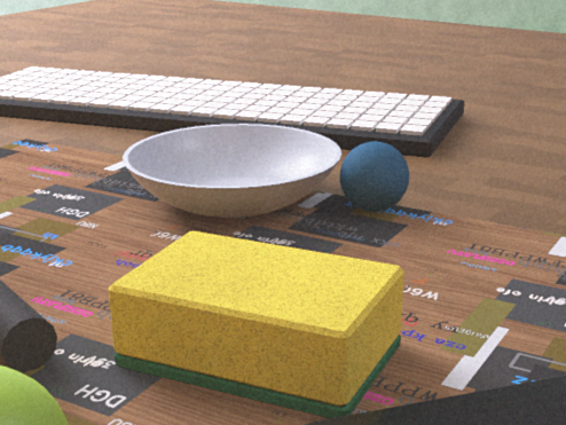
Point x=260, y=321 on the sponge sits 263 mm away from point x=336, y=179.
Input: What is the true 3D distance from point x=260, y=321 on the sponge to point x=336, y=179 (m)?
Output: 0.263 meters
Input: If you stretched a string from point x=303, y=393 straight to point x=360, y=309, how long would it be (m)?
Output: ~0.036 meters
